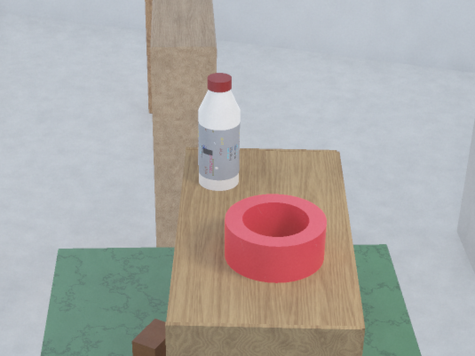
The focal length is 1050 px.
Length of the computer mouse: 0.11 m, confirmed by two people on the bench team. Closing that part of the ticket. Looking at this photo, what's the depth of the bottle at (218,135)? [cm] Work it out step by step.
True size ≈ 14.9 cm
Edge pixels: (219, 73), (219, 190)
Apparent size = 190 − 73 = 117 px
Distance from the camera = focal length × true size / apparent size = 1050 × 14.9 / 117 = 133.7 cm
